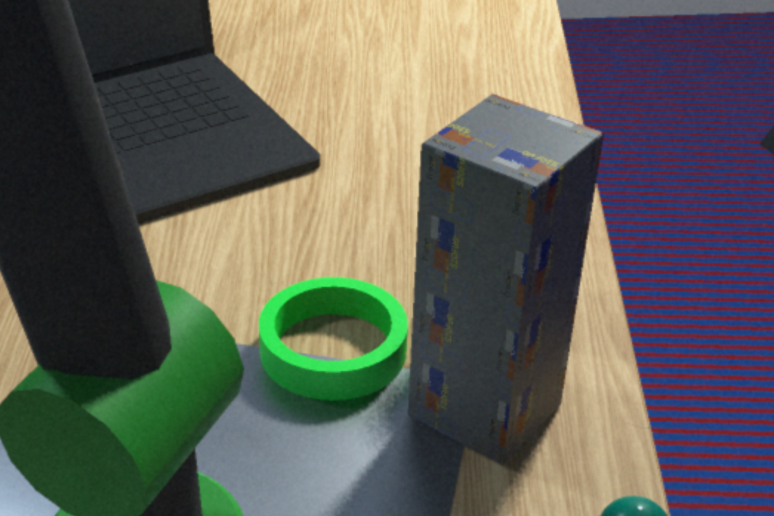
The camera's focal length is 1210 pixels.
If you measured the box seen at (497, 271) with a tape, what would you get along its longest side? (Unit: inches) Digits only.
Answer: 8.1
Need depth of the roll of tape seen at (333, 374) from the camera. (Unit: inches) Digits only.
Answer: 29.4
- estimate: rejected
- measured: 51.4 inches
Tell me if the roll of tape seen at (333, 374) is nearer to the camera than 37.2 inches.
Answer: Nope.
